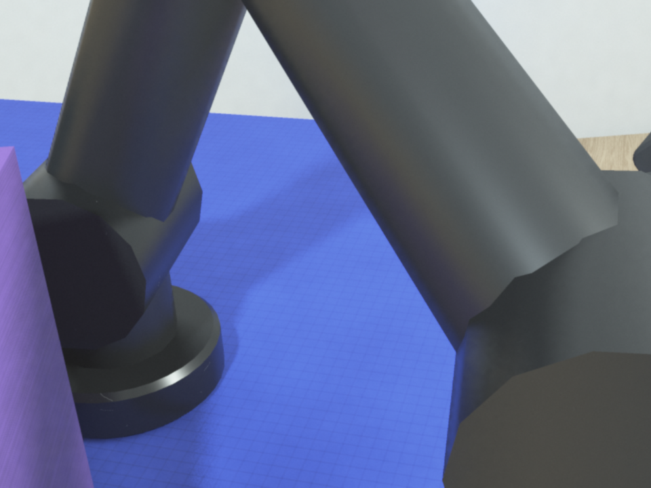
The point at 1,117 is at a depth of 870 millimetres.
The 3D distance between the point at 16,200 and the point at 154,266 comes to 103 millimetres.
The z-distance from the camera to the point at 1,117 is 870 millimetres.
